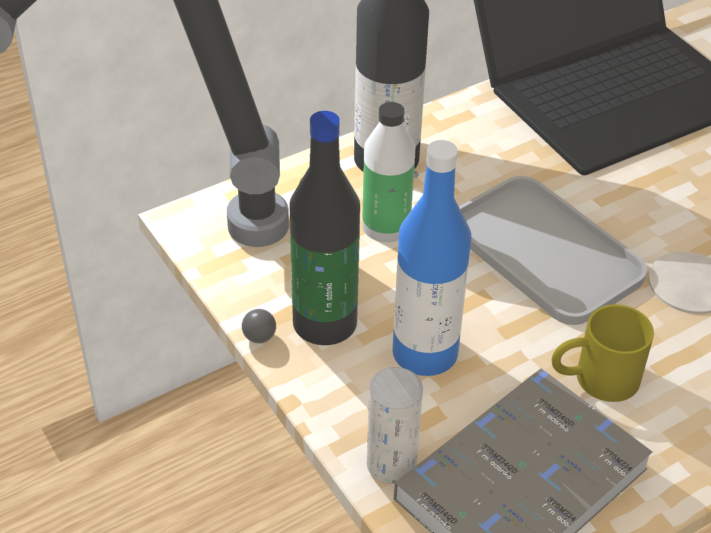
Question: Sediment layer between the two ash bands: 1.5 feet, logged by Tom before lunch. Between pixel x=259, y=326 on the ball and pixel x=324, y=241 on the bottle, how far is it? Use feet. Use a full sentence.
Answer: The 3D distance between pixel x=324, y=241 on the bottle and pixel x=259, y=326 on the ball comes to 0.5 feet.

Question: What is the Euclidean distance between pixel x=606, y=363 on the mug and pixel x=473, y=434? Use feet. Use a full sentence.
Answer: Measured point to point, pixel x=606, y=363 on the mug and pixel x=473, y=434 are 0.6 feet apart.

